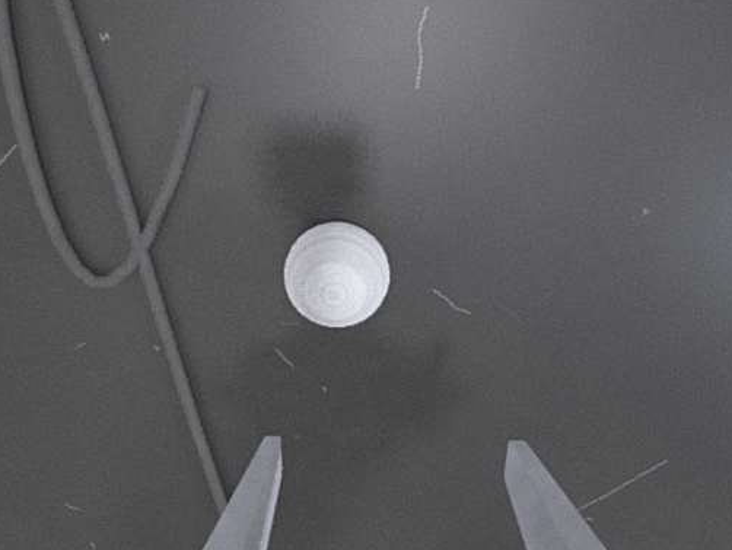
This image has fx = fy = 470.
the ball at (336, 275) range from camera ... 6.8 in
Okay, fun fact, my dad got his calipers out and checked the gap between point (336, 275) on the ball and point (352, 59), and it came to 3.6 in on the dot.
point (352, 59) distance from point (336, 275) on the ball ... 3.6 in
